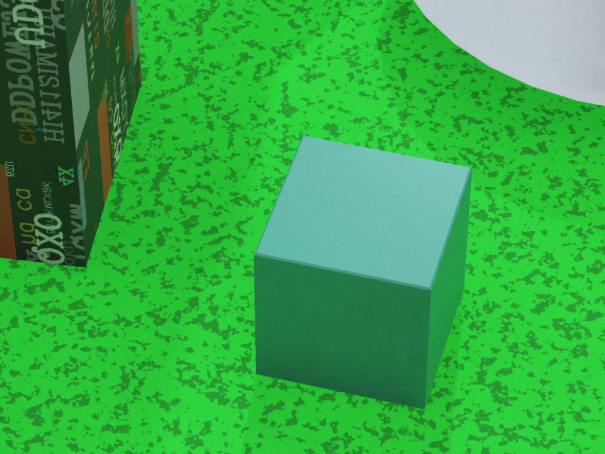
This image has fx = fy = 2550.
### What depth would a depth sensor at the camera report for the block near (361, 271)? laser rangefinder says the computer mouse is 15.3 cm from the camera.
Roughly 72 cm from the viewpoint.

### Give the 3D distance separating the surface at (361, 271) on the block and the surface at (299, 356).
Just about 4.3 cm.

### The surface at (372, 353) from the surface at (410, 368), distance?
Close to 1.2 cm.

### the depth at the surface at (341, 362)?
Close to 74.7 cm.

